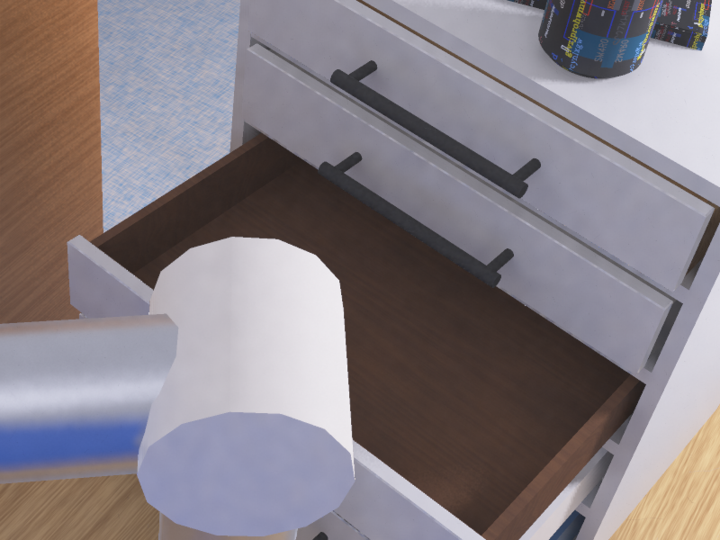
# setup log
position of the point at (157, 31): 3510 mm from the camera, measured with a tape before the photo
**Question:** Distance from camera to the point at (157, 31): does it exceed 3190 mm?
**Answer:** yes

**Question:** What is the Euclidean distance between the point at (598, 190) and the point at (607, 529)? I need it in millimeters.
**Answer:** 504 mm

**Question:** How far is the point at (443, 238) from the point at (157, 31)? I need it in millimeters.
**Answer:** 2459 mm

